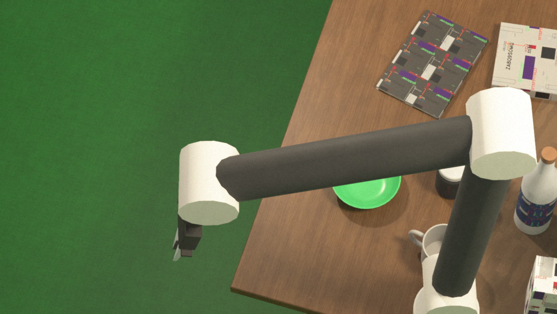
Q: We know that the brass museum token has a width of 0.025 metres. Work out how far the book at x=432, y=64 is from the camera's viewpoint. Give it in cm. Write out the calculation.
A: Actual size ~ 15.8 cm
Endpoints: (403, 45), (462, 82)
Size in the image = sqrt((462 - 403)**2 + (82 - 45)**2) = 70 px
Focal length ~ 1450 px
Distance from the camera = focal length * actual size / size in the image = 1450 * 15.8 / 70 = 327.3 cm
